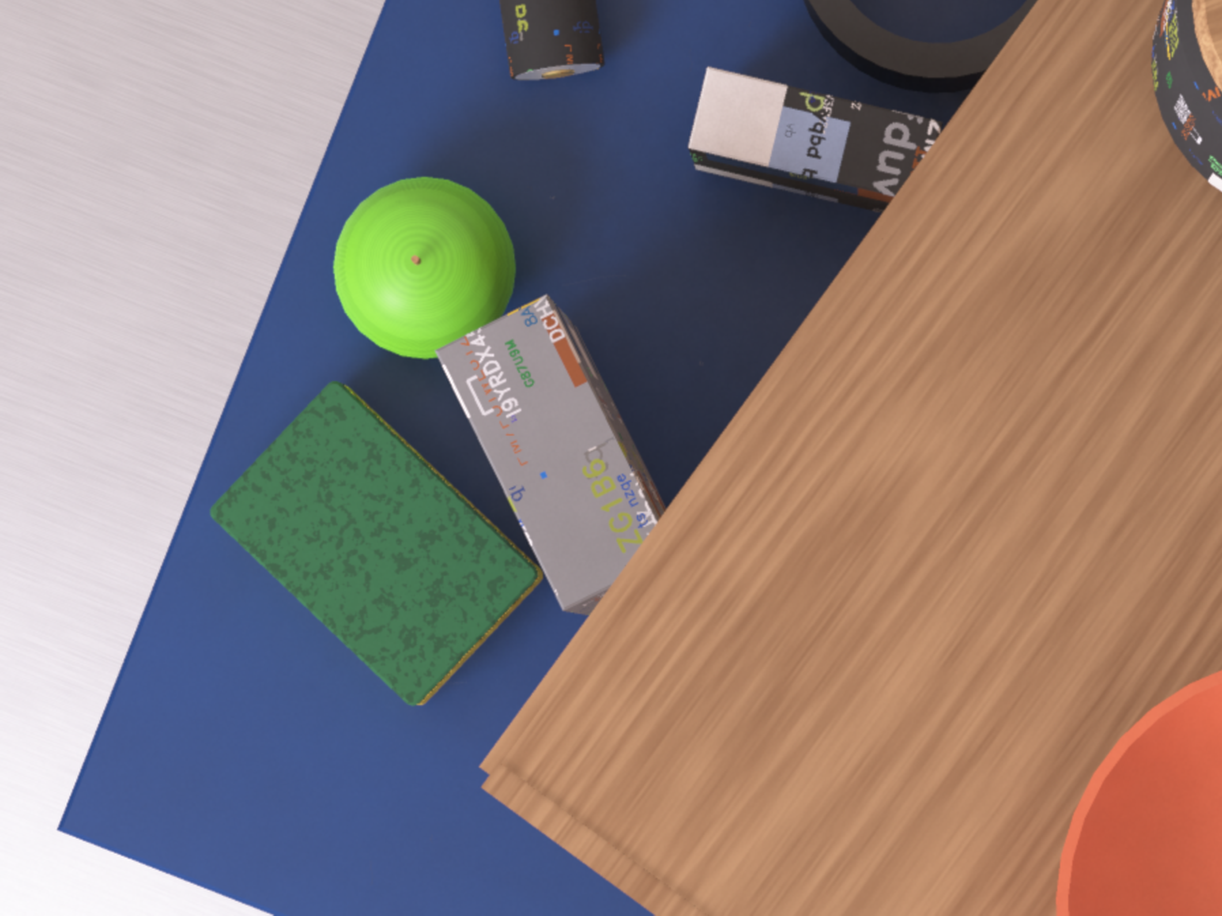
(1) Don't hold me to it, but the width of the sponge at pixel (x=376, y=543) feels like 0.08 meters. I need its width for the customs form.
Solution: 0.06 meters or so.
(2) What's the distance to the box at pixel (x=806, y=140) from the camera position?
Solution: Looks like 1.74 meters.
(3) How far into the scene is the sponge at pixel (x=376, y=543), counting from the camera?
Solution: The camera is 1.78 meters from the sponge at pixel (x=376, y=543).
